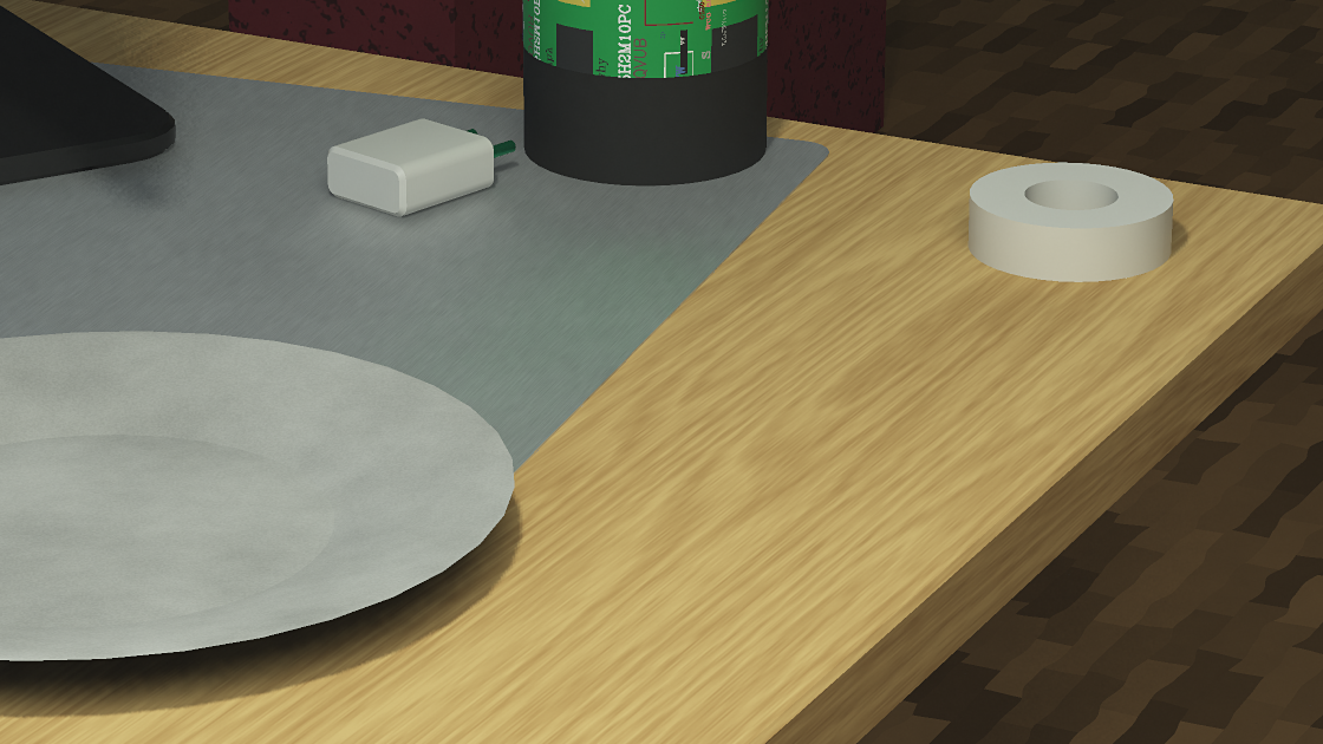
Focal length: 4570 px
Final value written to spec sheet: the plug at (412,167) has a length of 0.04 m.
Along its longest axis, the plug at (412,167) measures 0.04 m.
